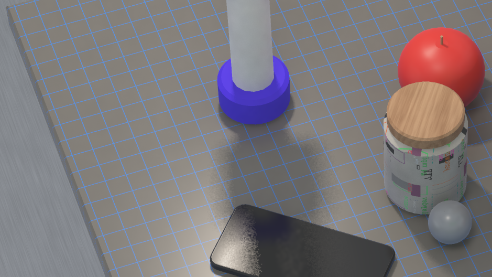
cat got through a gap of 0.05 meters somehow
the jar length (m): 0.12
